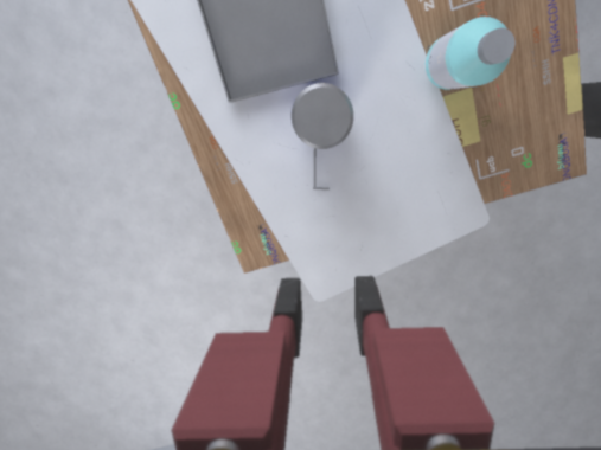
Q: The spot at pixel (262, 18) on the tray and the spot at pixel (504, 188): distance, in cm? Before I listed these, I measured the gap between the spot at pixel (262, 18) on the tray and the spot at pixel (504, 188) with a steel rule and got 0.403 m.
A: 40.3
